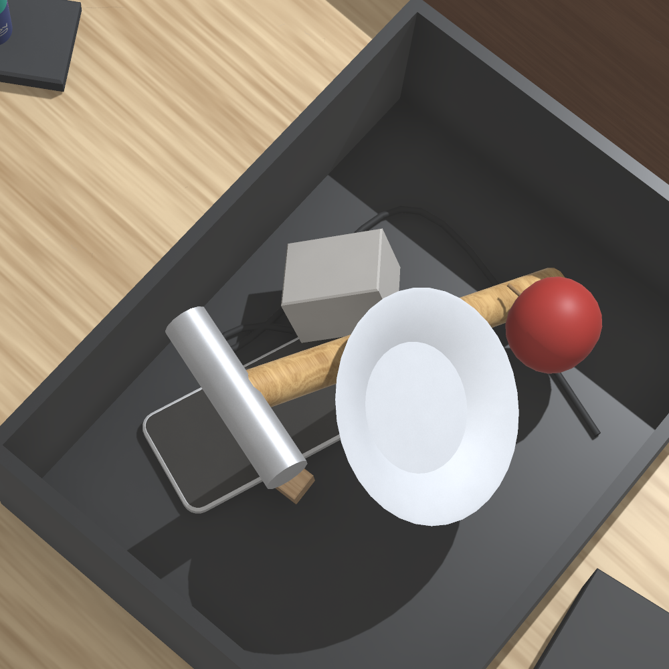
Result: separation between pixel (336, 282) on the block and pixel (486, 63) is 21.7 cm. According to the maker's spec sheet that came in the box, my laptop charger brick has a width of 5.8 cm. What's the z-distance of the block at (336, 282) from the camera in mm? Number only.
1560
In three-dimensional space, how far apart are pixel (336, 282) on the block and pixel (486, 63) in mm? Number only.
217
